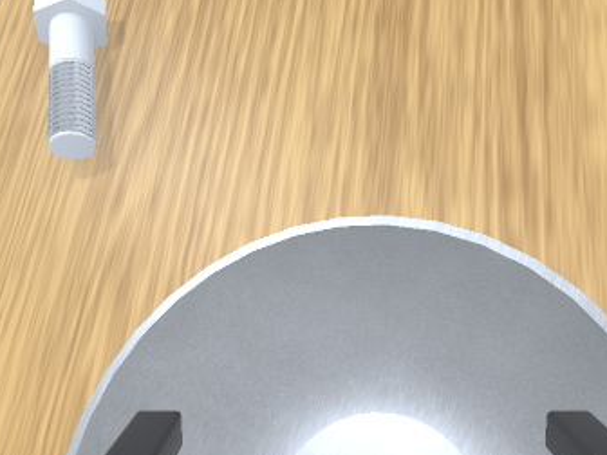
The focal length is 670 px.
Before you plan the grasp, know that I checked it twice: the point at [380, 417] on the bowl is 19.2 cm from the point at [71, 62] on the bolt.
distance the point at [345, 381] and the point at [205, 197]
9.5 cm
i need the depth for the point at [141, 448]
11.5 cm
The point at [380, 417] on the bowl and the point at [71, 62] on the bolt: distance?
19.2 cm
